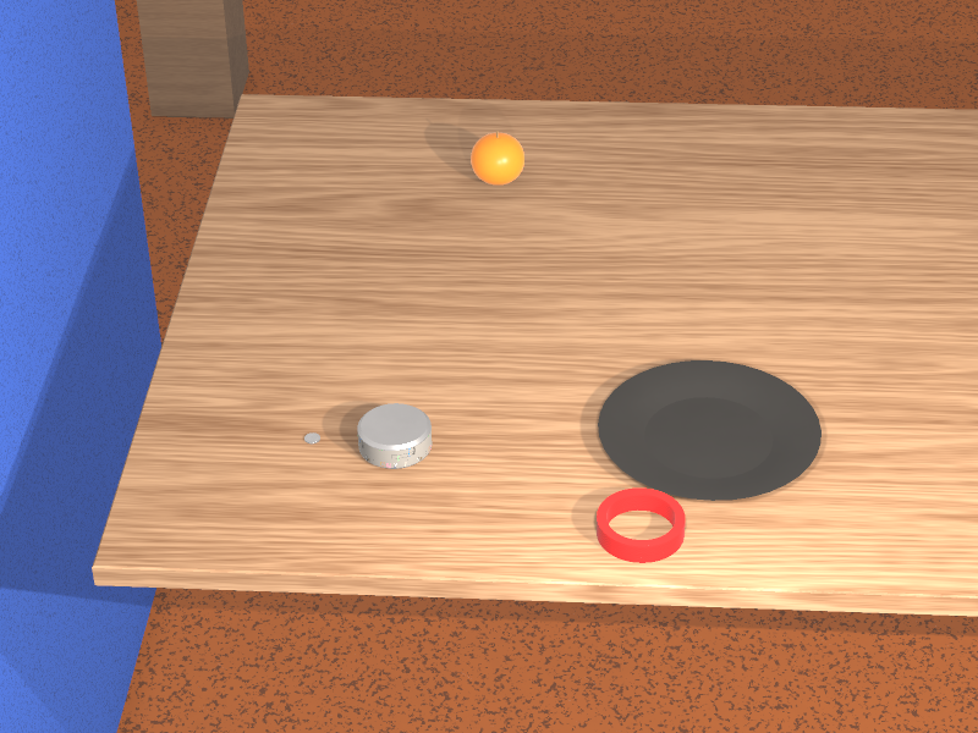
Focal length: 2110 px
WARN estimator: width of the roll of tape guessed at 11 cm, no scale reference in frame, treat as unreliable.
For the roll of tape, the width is 9 cm.
